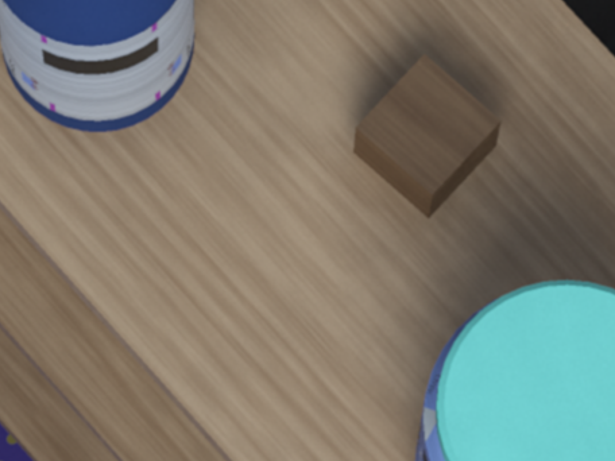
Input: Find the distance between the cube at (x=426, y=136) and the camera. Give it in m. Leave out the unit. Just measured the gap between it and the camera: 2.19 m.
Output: 2.19
